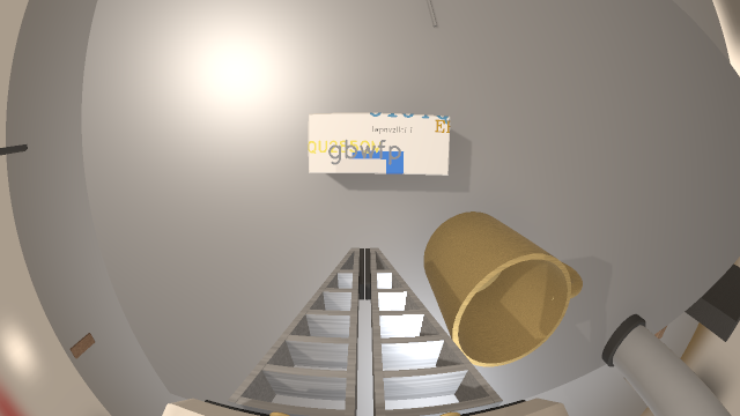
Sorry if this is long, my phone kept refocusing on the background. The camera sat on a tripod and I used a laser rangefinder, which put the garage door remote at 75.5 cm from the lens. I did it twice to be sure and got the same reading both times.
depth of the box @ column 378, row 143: 15.2 cm.
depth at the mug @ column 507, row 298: 17.8 cm.
